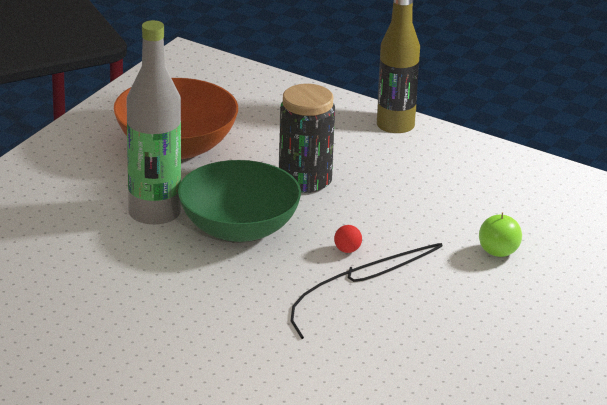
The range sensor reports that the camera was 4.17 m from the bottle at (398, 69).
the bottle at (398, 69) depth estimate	4.17 m
